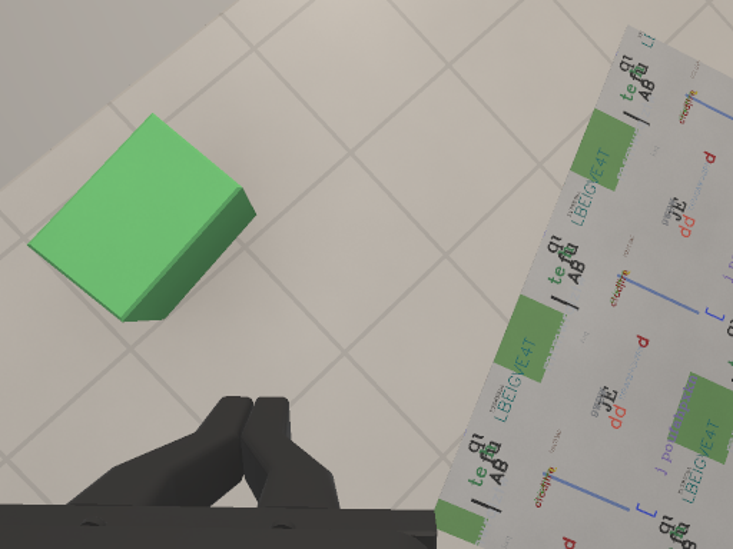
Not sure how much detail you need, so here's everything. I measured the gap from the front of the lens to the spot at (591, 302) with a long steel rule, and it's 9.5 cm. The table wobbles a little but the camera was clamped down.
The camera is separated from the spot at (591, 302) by 9.5 cm.
